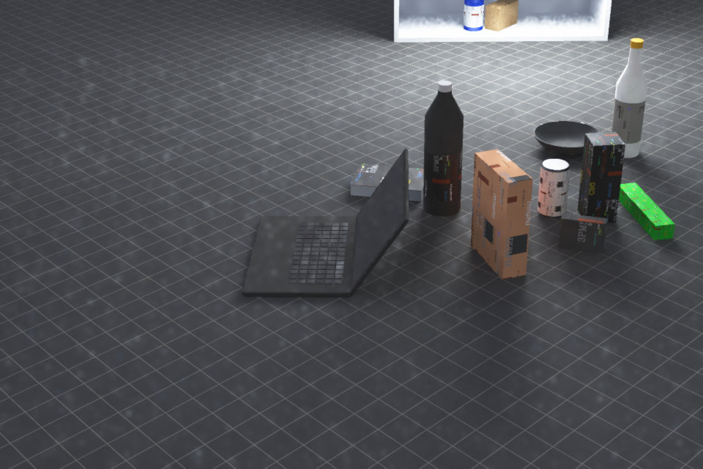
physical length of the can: 0.4 feet
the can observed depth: 7.7 feet
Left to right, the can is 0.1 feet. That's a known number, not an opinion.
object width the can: 0.1 feet
